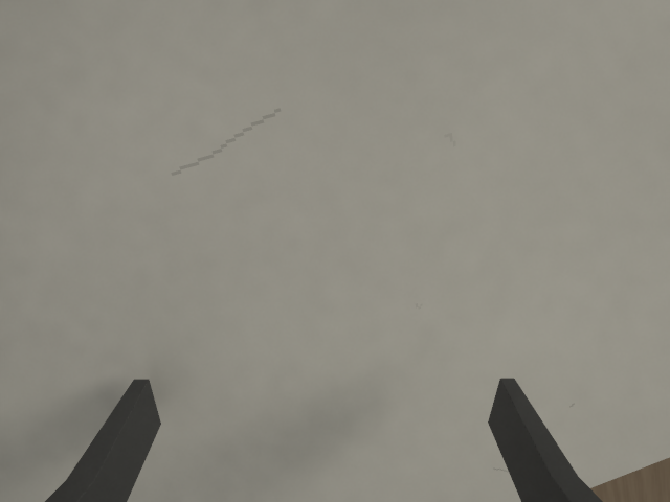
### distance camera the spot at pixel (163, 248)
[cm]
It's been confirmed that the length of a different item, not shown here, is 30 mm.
10

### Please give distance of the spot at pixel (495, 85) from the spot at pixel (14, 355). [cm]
14.2

